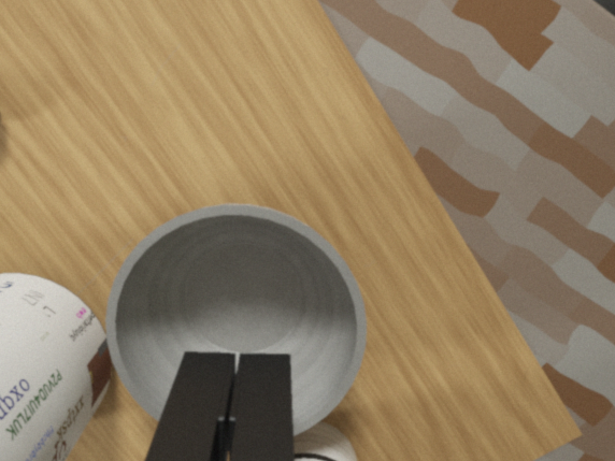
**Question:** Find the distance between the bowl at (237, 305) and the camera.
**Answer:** 0.198 m.

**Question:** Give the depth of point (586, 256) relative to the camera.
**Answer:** 0.203 m.

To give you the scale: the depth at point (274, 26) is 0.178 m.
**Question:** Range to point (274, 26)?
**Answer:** 0.178 m.

